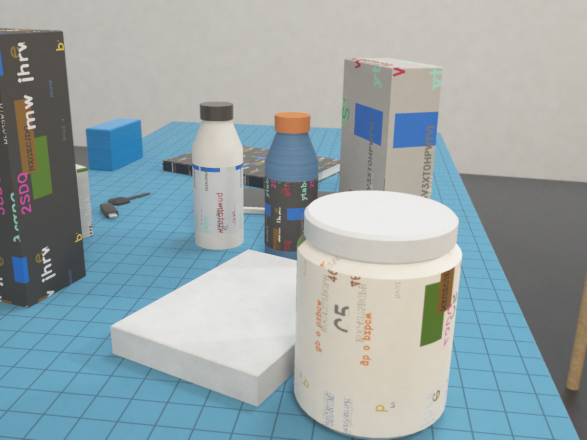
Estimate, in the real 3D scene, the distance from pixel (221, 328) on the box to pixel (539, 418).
about 19.5 cm
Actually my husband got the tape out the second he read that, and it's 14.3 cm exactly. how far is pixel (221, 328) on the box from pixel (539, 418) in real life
14.3 cm
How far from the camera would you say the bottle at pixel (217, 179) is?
about 42 cm
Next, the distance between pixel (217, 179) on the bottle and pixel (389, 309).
about 22 cm
